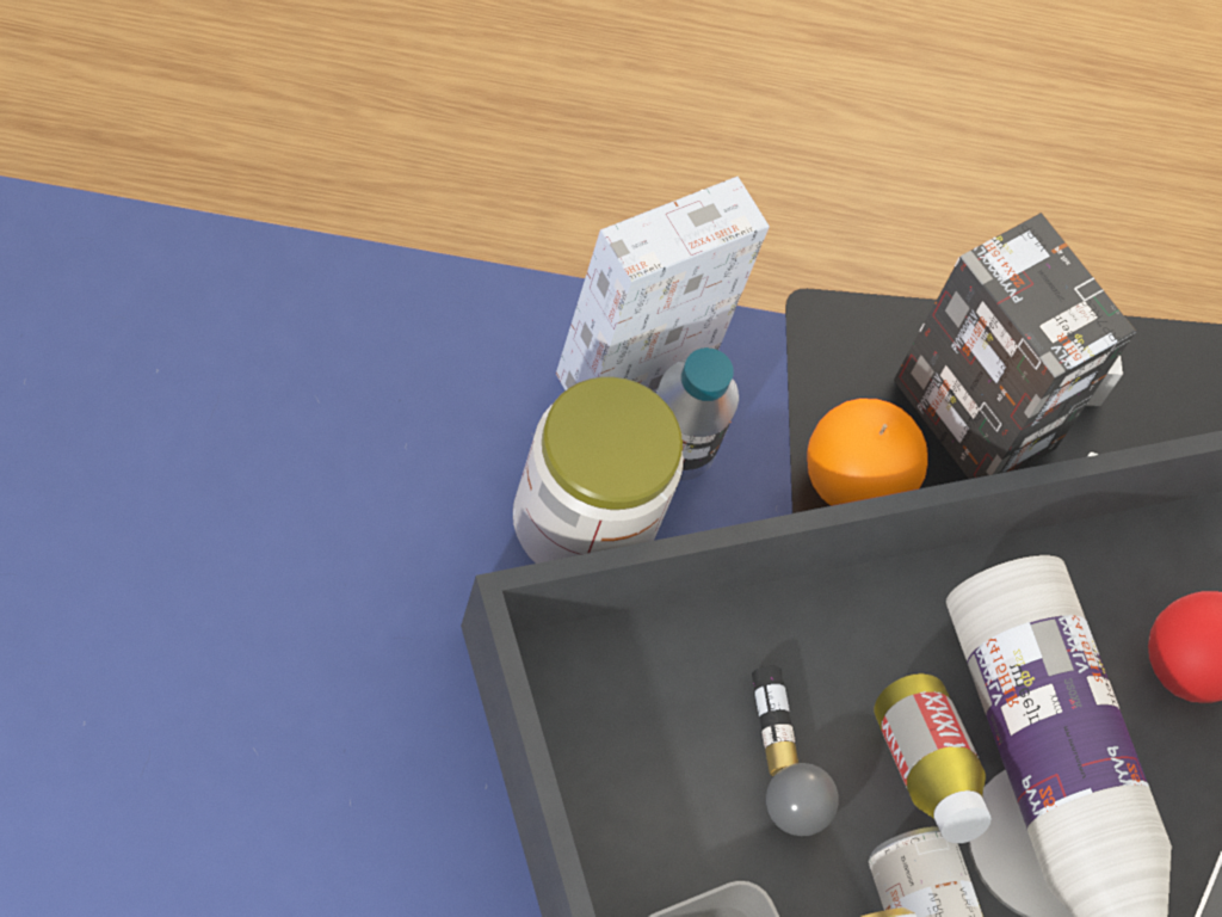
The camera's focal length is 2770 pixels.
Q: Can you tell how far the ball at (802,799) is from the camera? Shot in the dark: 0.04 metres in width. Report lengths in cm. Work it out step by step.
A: Actual size ≈ 4.1 cm
Opposite edges: (766, 799), (837, 799)
Apparent size = 837 − 766 = 71 px
Distance = focal length × actual size / apparent size = 2770 × 4.1 / 71 = 160.0 cm
